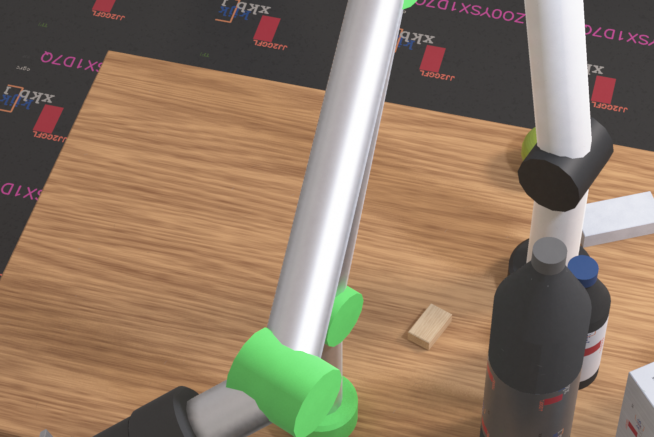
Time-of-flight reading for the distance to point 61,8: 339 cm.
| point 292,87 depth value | 215 cm |
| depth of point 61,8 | 339 cm |
